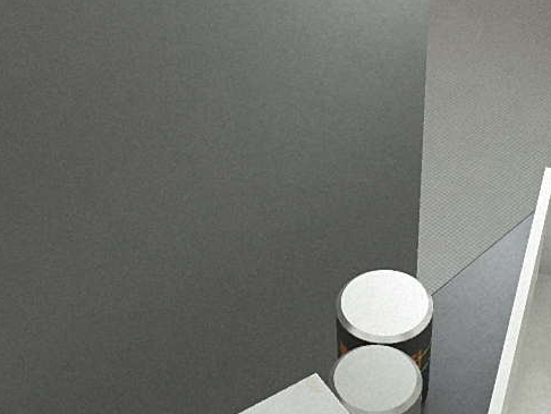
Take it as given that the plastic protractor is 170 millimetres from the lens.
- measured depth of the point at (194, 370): 1207 millimetres
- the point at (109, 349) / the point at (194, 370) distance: 148 millimetres
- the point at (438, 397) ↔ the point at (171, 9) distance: 385 millimetres
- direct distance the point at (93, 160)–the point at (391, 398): 351 millimetres
